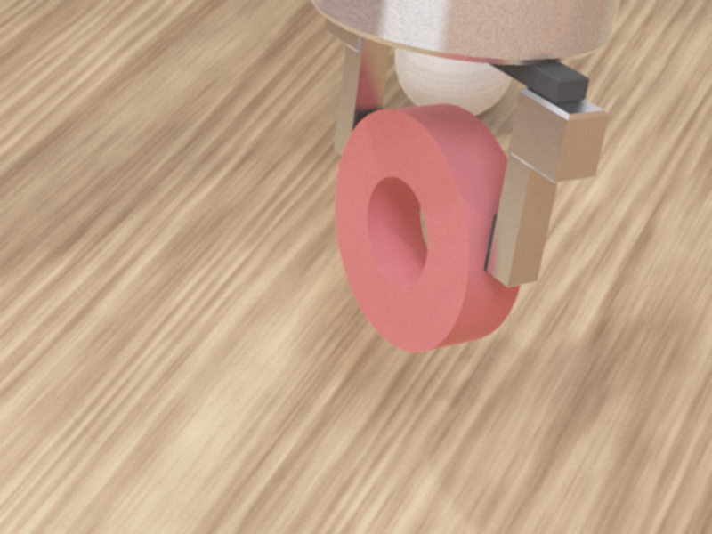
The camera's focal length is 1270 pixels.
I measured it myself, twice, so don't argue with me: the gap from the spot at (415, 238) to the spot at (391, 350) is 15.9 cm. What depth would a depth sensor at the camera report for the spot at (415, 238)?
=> About 53.9 cm
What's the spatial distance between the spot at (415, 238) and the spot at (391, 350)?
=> 15.9 cm
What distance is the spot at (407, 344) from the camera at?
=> About 51.5 cm
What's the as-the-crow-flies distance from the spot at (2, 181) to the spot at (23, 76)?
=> About 11 cm
